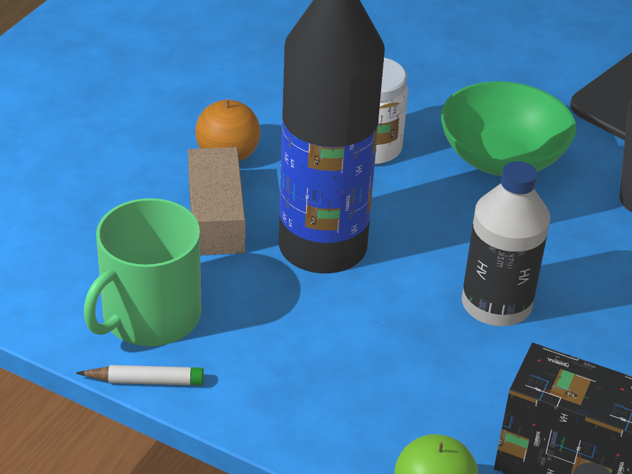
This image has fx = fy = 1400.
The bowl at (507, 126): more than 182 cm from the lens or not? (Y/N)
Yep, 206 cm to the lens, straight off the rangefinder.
Y
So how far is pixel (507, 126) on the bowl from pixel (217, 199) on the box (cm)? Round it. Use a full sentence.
Between pixel (507, 126) on the bowl and pixel (217, 199) on the box, the distance is 48 cm.
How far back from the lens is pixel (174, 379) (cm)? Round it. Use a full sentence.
The camera sees pixel (174, 379) at a depth of 166 cm.
